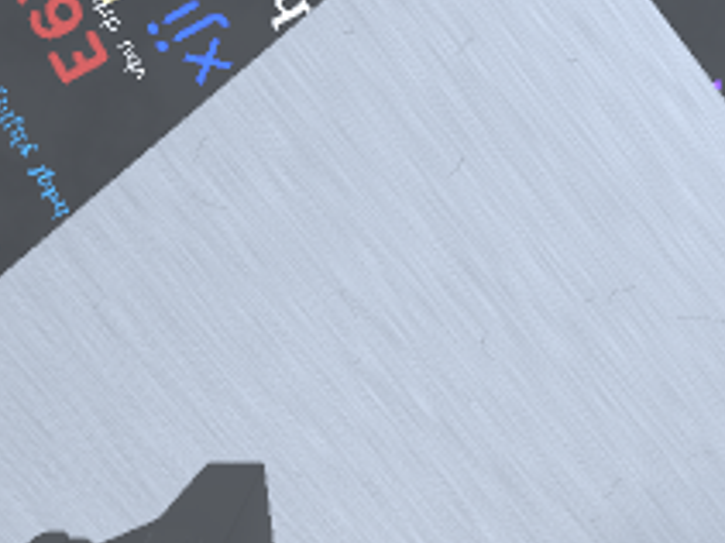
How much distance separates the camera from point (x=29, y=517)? The z-distance from the camera to point (x=29, y=517) is 0.296 m.
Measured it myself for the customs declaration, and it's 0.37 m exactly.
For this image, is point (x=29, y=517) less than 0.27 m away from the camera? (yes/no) no
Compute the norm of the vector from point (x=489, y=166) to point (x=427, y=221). The vector from point (x=489, y=166) to point (x=427, y=221) has a length of 0.028 m.
